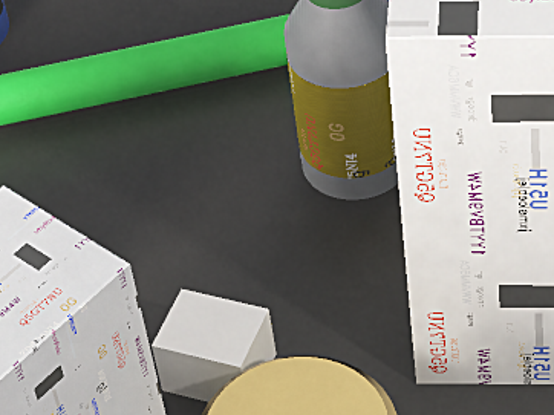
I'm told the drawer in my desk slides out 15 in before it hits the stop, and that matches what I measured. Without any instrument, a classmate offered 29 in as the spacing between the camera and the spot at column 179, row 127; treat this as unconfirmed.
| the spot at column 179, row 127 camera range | 40 in |
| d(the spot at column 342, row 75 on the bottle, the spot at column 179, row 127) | 5 in |
